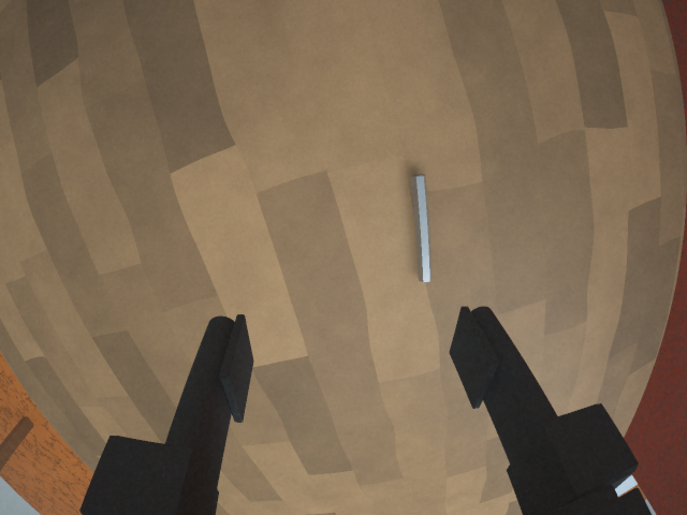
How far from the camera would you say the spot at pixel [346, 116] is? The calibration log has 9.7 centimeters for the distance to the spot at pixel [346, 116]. 9.7 centimeters
